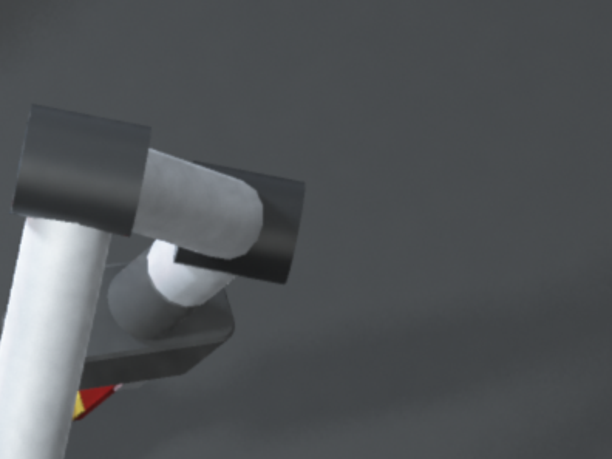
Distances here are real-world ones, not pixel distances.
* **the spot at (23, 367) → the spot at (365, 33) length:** 89 cm
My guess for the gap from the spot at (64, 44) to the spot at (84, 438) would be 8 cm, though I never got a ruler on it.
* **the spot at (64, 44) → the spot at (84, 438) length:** 34 cm
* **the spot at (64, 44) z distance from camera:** 392 cm
